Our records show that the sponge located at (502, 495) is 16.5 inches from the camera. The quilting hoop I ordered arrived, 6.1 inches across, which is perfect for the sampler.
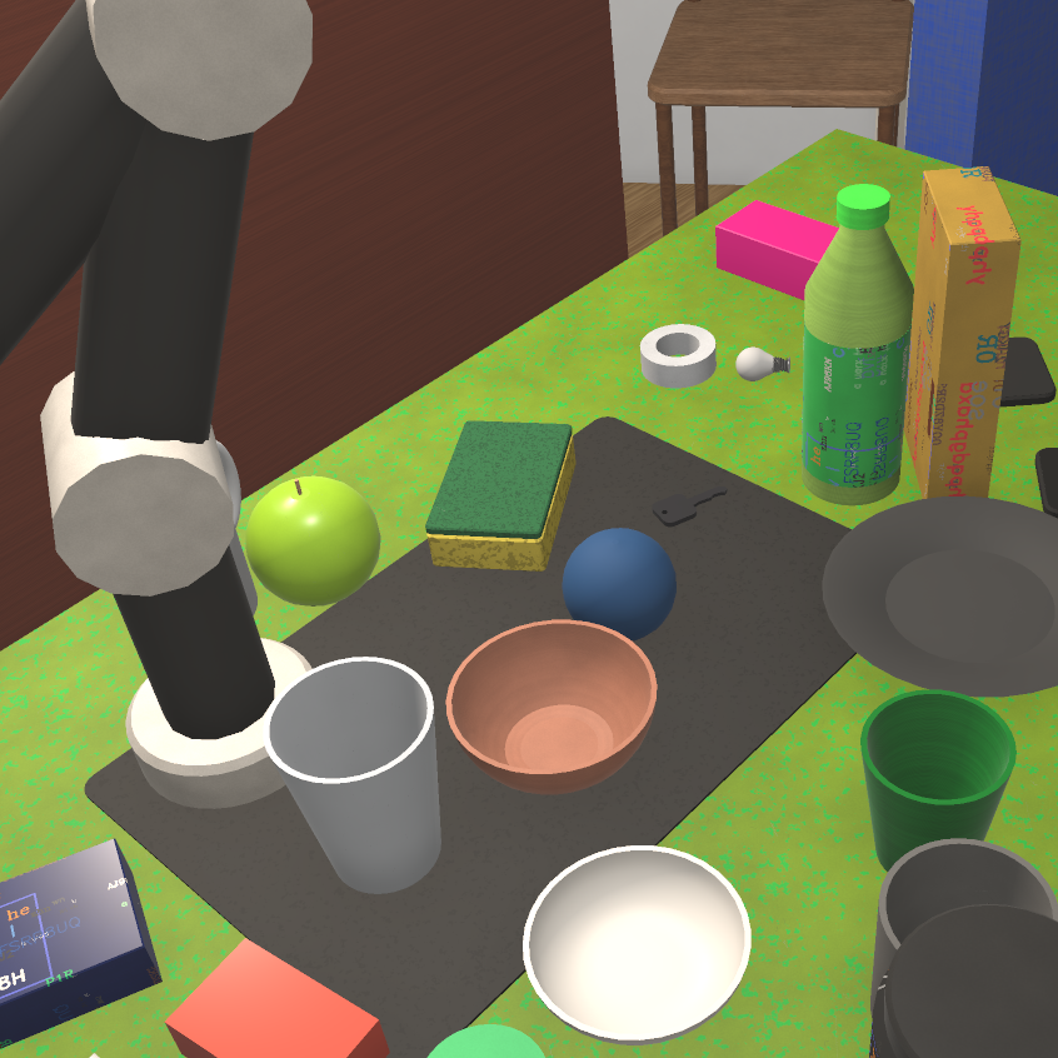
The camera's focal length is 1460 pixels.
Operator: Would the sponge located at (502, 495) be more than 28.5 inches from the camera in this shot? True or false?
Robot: False
